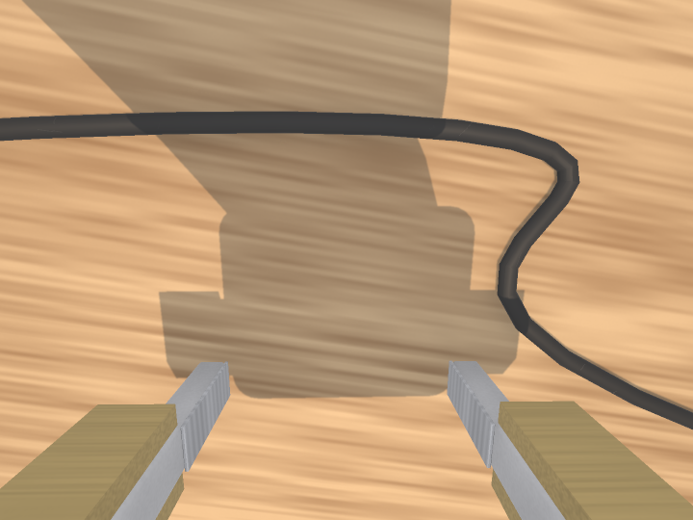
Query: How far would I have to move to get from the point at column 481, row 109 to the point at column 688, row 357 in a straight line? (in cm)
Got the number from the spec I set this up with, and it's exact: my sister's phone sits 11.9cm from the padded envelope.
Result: 13.1cm
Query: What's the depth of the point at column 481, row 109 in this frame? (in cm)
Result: 11.1cm
